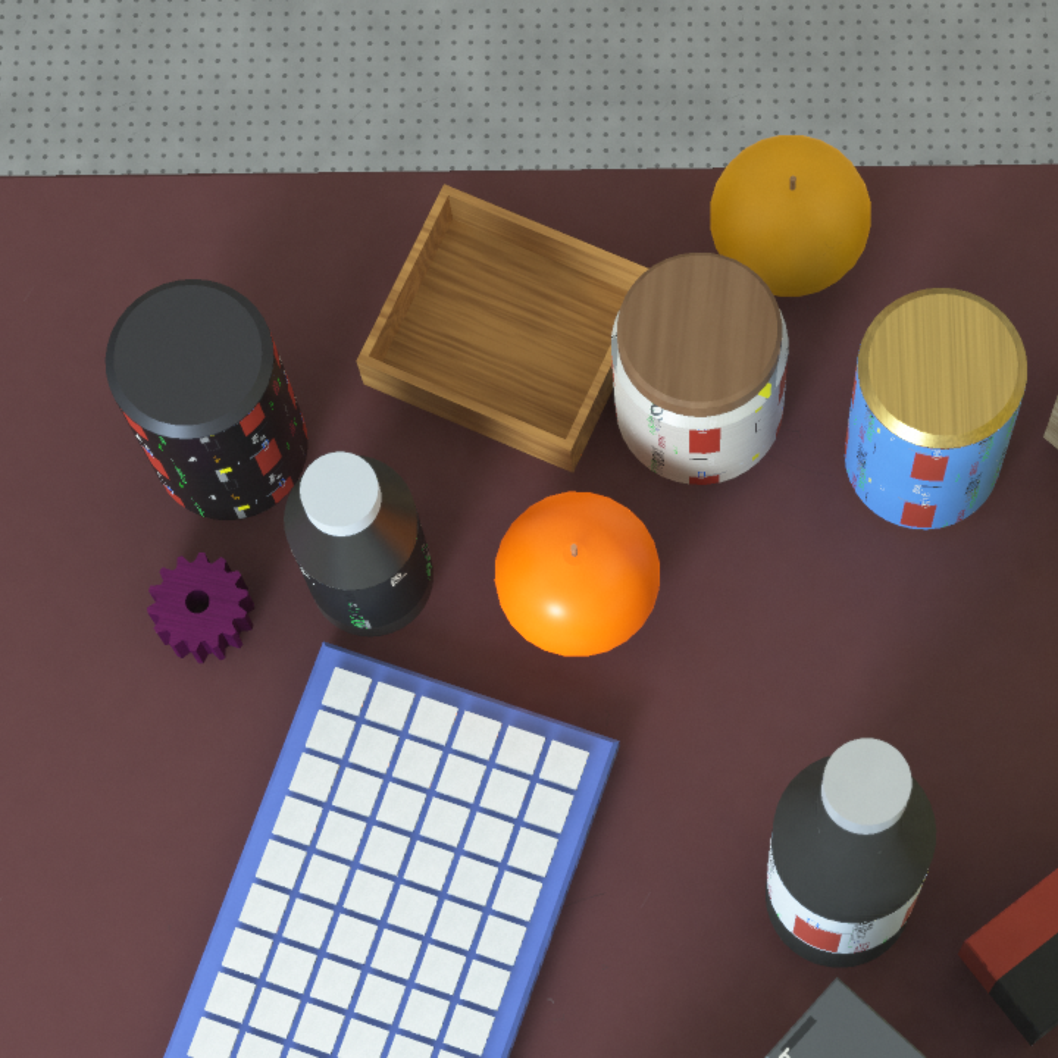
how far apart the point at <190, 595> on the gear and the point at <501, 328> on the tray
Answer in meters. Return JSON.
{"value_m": 0.18}
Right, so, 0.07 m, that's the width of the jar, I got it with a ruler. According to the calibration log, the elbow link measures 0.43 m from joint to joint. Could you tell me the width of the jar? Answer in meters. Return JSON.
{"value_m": 0.07}
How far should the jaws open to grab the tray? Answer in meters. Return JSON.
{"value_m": 0.1}
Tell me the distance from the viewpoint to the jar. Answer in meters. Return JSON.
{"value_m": 1.28}
